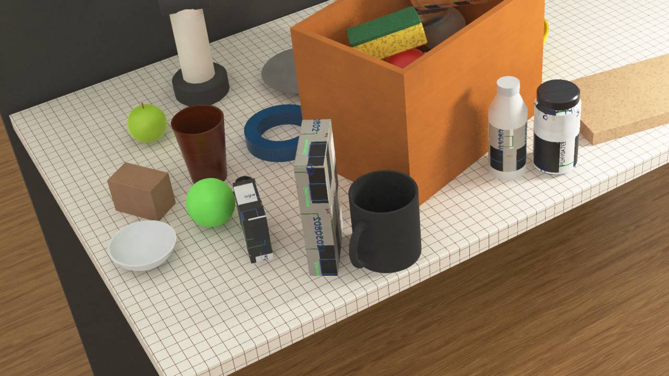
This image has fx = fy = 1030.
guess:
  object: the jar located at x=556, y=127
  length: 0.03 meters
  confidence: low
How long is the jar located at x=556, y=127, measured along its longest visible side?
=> About 0.13 meters.
